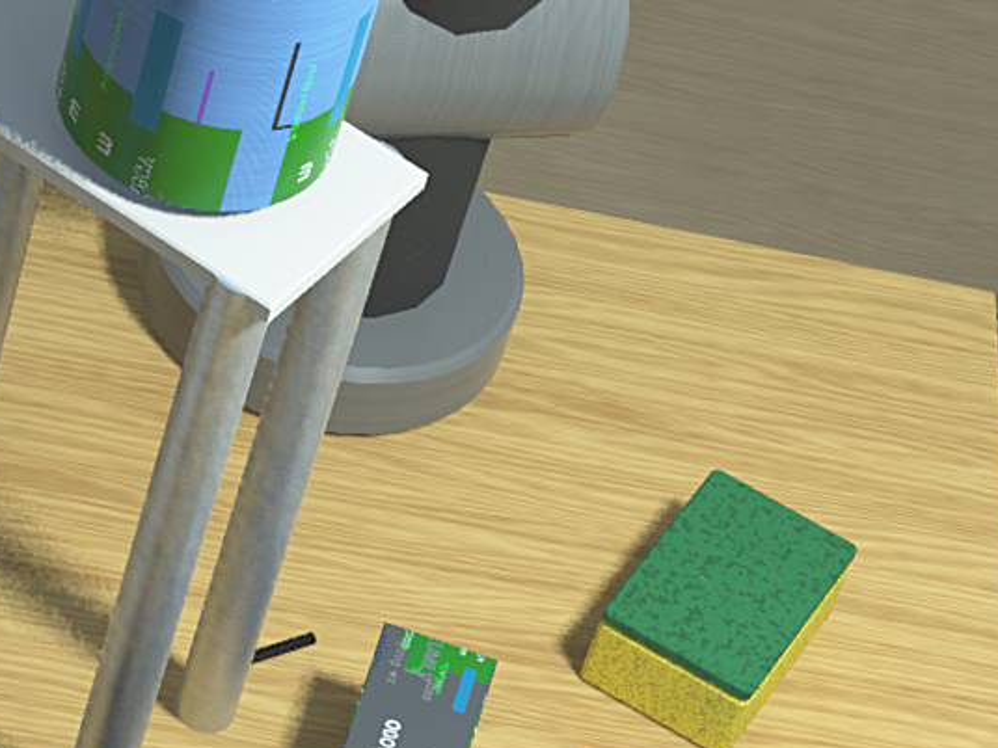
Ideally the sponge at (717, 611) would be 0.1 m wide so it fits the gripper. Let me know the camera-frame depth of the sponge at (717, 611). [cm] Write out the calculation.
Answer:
Real size ≈ 6.7 cm
Opposite edges: (638, 565), (798, 656)
Size in the image = sqrt((798 - 638)^2 + (656 - 565)^2) = 184 px
Focal length ≈ 5420 px
Distance = focal length * real size / size in the image = 5420 * 6.7 / 184 = 197.4 cm
